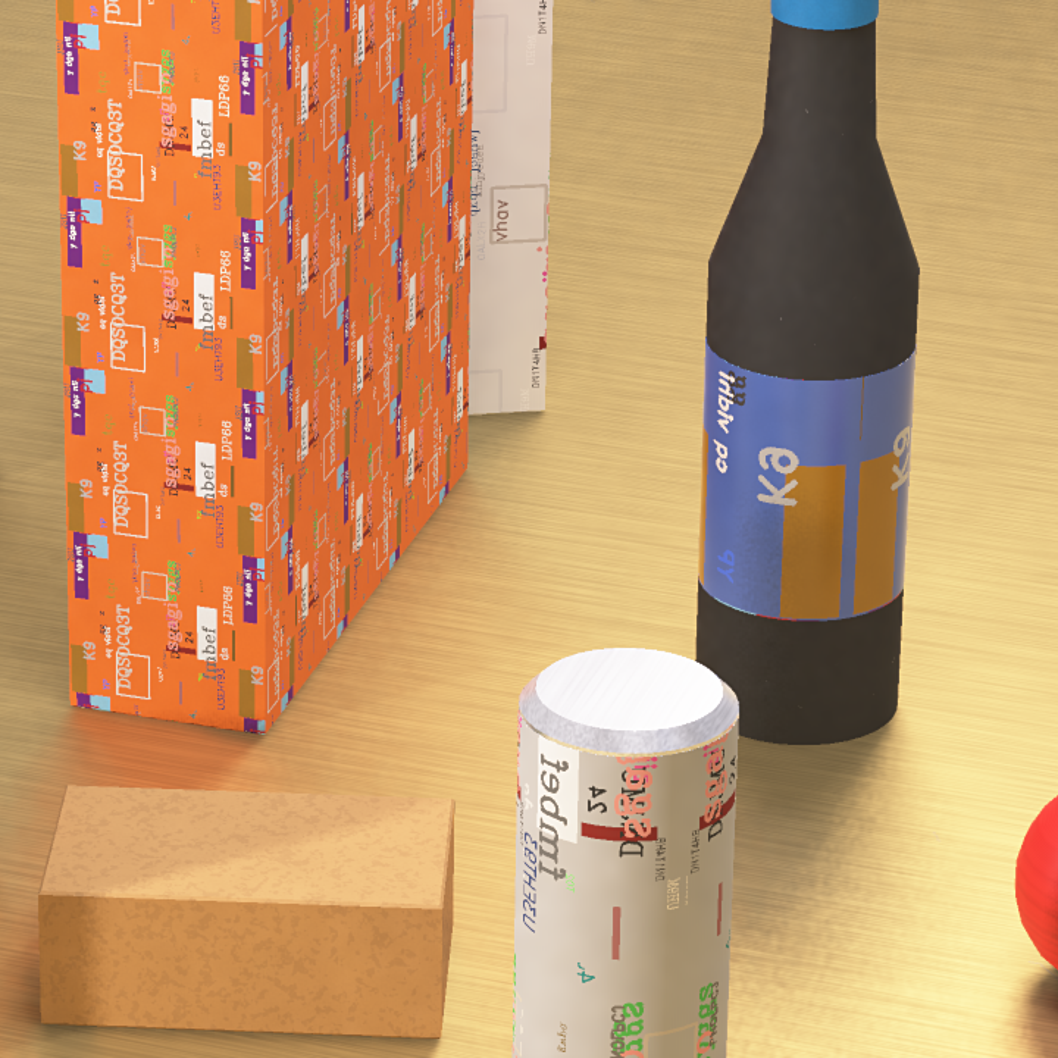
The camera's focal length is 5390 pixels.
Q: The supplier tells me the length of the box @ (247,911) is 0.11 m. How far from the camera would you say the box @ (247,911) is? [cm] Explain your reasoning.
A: True size = 11.0 cm (your figure)
Endpoints: (38, 904), (451, 918)
Apparent size = sqrt((451 - 38)^2 + (918 - 904)^2) = 413 px
Distance = focal length * true size / apparent size = 5390 * 11.0 / 413 = 143.6 cm
